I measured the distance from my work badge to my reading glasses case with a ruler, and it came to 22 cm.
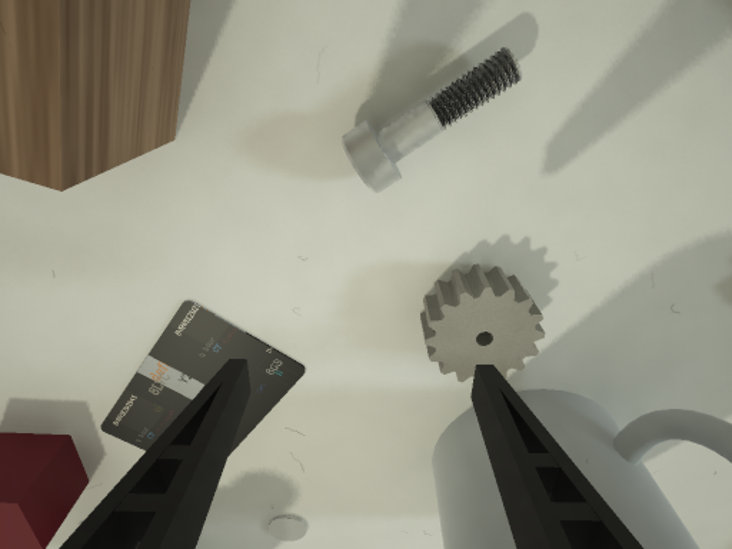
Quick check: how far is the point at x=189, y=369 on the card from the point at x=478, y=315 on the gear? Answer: about 11.5 cm
